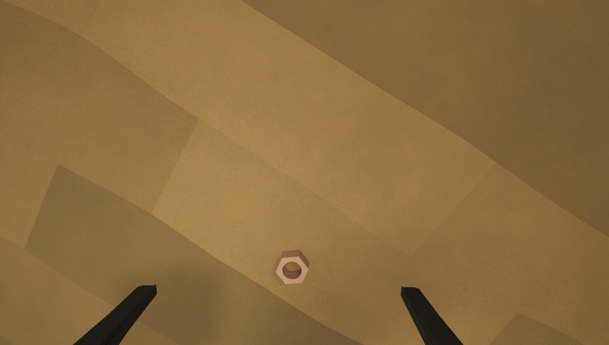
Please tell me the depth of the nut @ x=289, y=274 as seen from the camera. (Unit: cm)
Roughly 14.1 centimeters.
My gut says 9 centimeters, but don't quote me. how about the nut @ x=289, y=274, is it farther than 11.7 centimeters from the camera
Yes.
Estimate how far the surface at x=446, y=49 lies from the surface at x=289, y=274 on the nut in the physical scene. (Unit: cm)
I get 11.4 centimeters.
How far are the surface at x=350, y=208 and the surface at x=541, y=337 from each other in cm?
Around 11.2 centimeters.
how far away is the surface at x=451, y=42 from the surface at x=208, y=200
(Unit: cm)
Around 11.9 centimeters, point to point.
